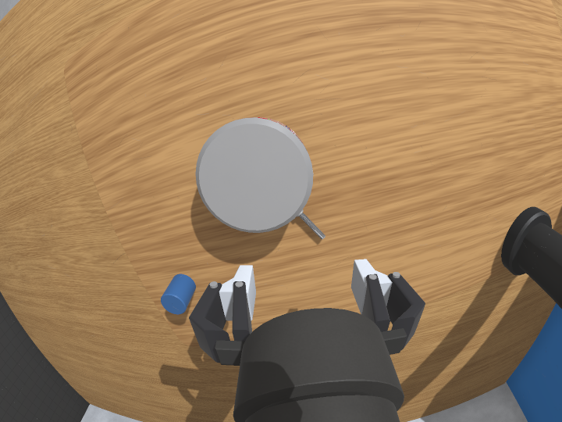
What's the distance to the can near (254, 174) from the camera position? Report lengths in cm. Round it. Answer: It's 17 centimeters away.
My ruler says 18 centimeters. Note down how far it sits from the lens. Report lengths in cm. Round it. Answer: 18 centimeters.
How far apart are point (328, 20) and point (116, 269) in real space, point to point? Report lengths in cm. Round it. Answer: 34 centimeters
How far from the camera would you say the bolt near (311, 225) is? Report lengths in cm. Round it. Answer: 23 centimeters from the camera.
